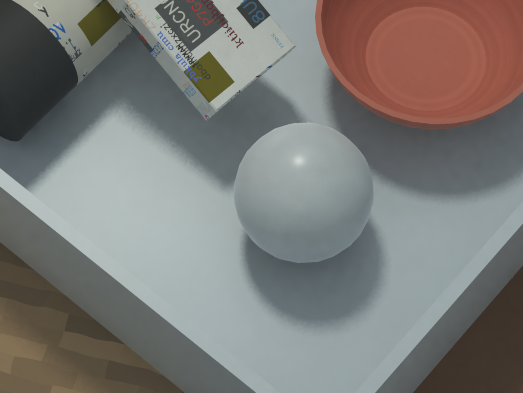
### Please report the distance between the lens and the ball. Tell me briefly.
Somewhere near 88.3 cm.

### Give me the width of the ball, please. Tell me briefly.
Somewhere near 6.5 cm.

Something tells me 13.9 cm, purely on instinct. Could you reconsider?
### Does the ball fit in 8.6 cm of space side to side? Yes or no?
yes

